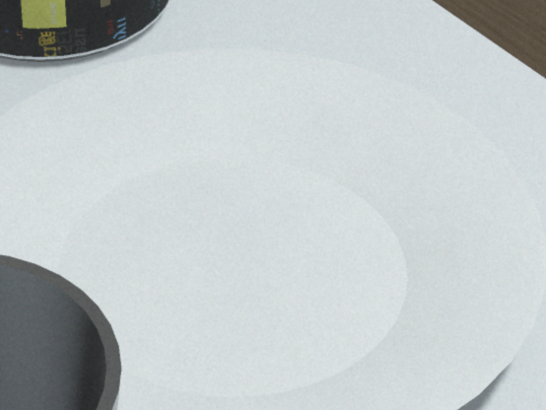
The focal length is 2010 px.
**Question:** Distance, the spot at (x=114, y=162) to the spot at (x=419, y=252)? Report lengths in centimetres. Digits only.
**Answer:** 9.7

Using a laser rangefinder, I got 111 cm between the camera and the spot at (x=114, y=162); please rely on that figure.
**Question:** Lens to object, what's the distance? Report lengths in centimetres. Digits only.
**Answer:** 111

